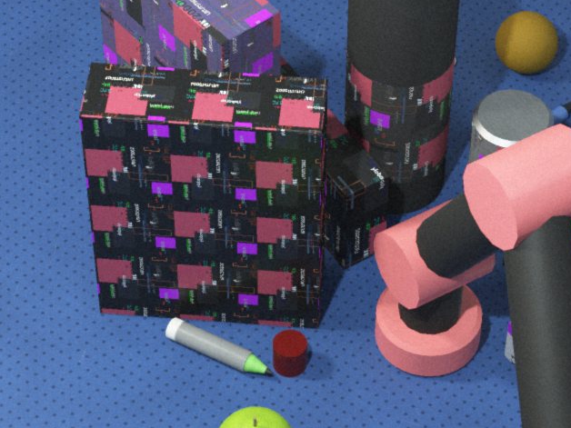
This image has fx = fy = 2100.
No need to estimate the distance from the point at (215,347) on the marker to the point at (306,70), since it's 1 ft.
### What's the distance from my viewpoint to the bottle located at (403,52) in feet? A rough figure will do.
5 ft

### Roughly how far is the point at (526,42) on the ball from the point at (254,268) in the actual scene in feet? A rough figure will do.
1 ft

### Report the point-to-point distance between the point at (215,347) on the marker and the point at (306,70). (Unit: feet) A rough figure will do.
1 ft

